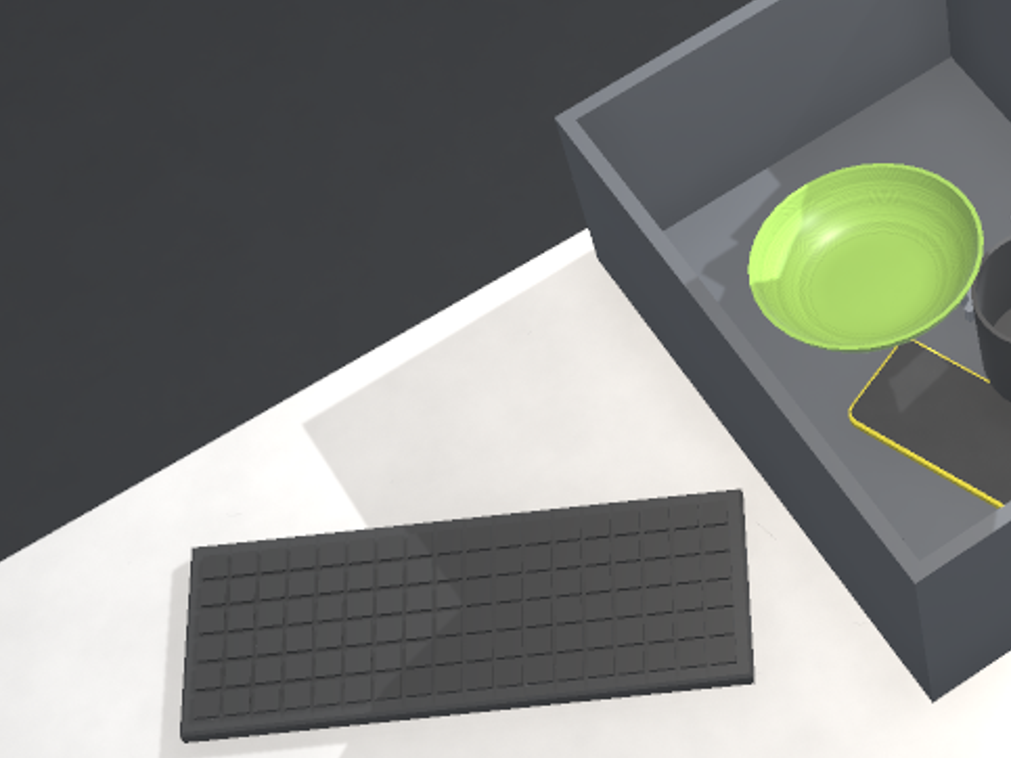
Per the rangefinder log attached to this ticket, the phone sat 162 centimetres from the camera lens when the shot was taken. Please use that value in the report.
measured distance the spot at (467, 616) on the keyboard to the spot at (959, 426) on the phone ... 31 centimetres
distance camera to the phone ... 162 centimetres
